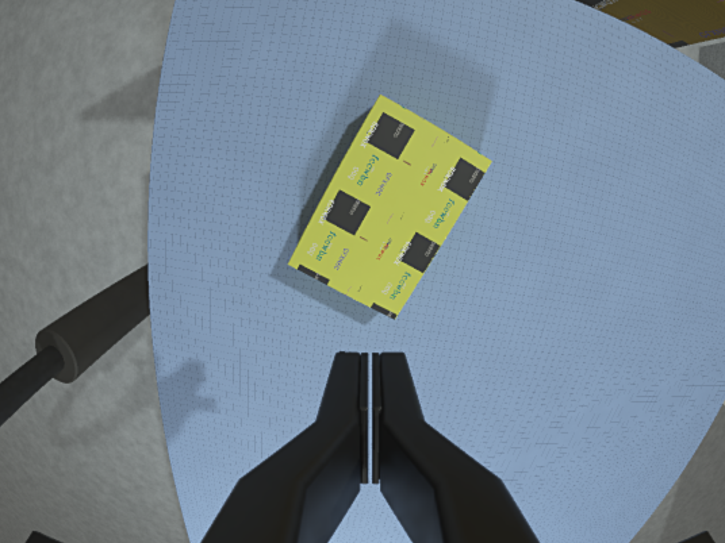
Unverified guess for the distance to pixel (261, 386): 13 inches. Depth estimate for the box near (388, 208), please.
Relative to the camera, the box near (388, 208) sits at a depth of 13.5 inches.
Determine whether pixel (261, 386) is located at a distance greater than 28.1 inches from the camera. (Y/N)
N
